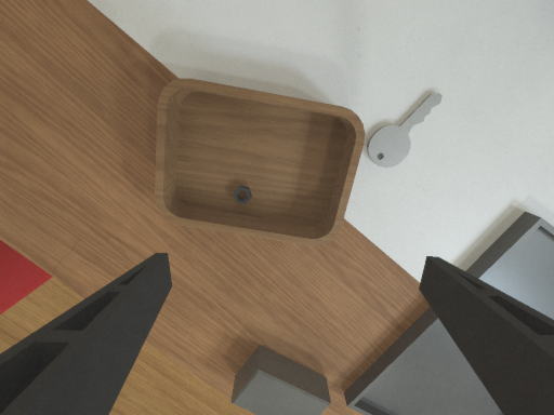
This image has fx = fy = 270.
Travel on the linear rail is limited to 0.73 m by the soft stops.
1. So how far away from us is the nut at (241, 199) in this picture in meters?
It's roughly 0.168 m from the lens.
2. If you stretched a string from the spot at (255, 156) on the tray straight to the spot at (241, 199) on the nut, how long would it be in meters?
I'd say 0.028 m.
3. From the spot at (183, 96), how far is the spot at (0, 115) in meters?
That's roughly 0.111 m.
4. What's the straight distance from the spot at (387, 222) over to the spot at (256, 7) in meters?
About 0.145 m, straight-line.
